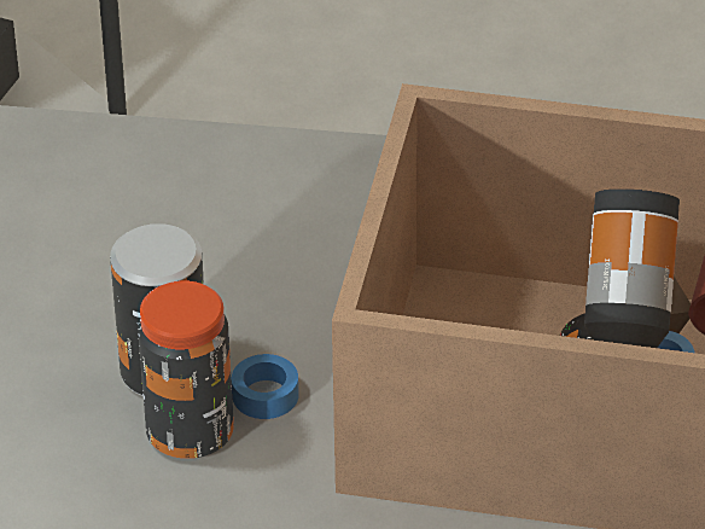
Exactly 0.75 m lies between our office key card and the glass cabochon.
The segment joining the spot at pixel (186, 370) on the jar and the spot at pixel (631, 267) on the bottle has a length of 0.32 m.
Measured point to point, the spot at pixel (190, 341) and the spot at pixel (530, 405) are 0.24 m apart.
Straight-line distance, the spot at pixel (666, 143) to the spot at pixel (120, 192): 0.46 m.
